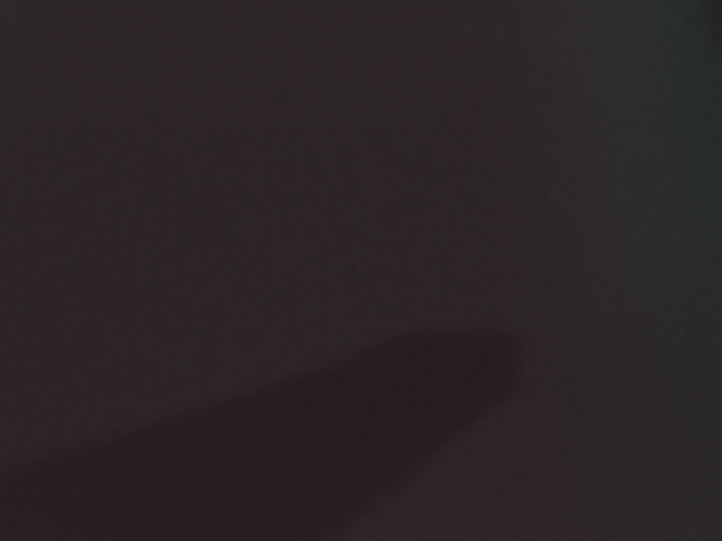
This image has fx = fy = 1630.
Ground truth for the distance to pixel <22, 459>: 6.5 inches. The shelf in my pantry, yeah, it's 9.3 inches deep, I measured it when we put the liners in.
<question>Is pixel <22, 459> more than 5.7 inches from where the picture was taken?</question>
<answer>yes</answer>
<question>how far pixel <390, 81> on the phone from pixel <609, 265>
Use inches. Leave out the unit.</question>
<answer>1.1</answer>
